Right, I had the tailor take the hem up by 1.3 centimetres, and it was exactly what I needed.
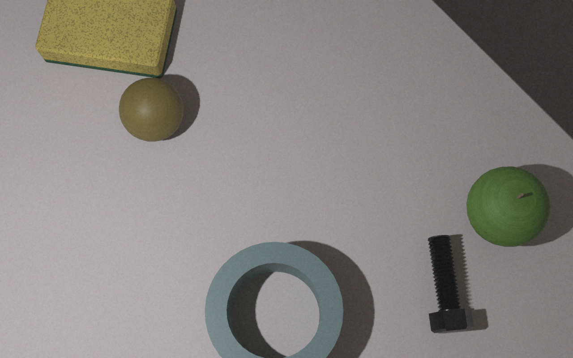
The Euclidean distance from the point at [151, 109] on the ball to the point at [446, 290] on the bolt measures 29.2 centimetres.
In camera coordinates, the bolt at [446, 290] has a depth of 63.5 centimetres.
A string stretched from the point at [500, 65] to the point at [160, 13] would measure 83.7 centimetres.
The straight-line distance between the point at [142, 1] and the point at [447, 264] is 36.4 centimetres.
